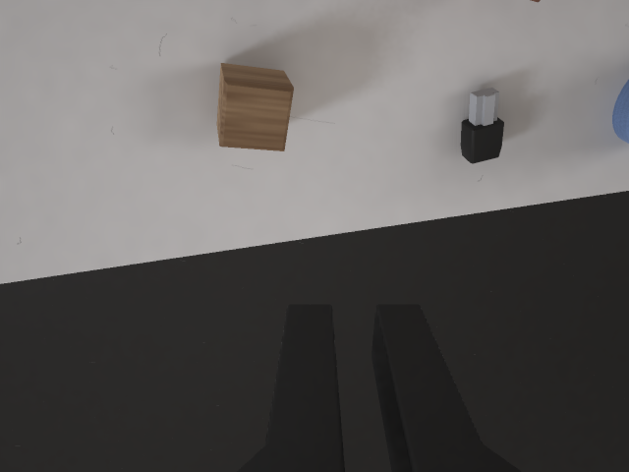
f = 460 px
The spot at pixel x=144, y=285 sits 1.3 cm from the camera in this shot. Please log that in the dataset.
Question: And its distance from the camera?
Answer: That 1.3 cm doesn't fit this picture. I'd estimate 1.301 meters.

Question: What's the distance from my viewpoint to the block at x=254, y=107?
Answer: 0.182 meters

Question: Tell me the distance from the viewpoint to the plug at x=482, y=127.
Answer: 0.226 meters

